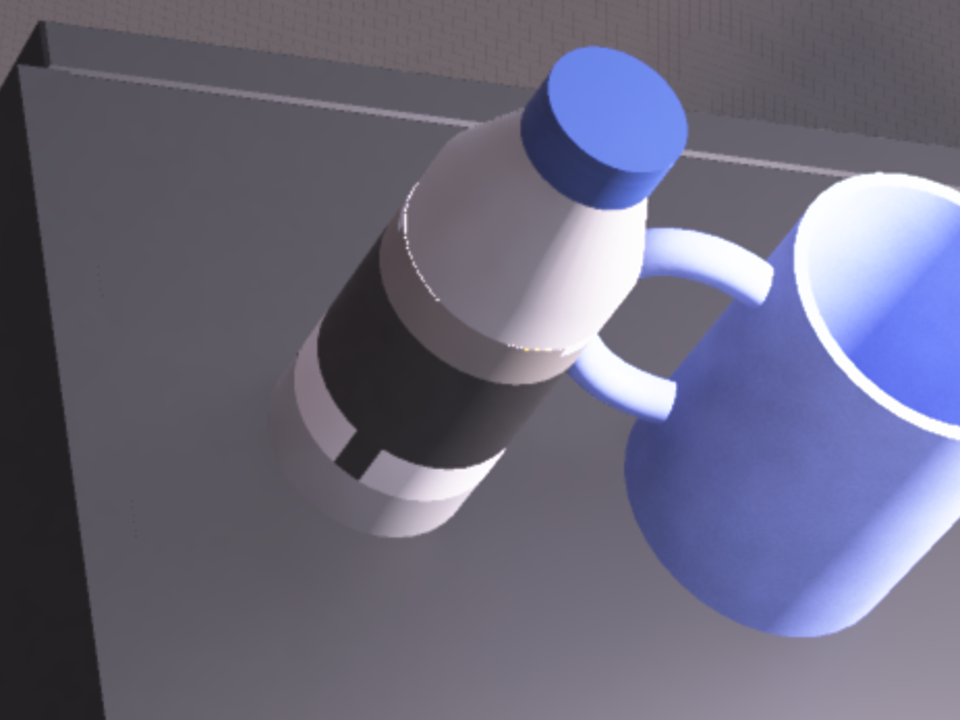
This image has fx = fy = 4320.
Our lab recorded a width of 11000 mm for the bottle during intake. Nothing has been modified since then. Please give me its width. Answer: 11000 mm can't be right. It looks like about 47 mm.
